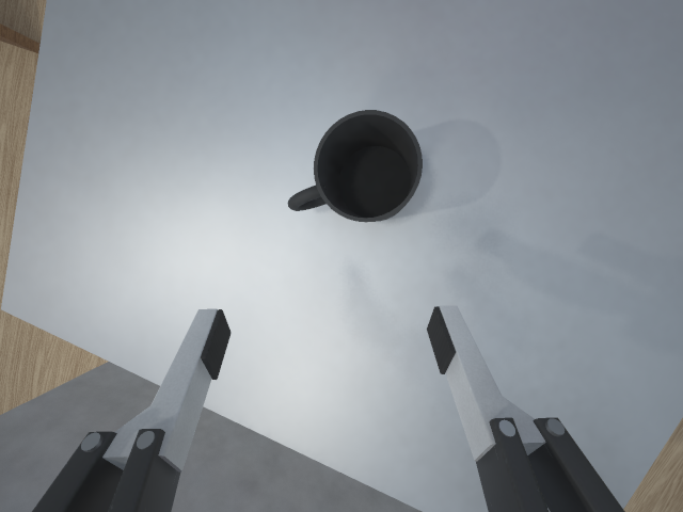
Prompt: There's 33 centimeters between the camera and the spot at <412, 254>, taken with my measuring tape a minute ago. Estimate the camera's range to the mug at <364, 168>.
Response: 32.3 centimeters

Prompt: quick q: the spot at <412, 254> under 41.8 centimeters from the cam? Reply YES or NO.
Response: YES

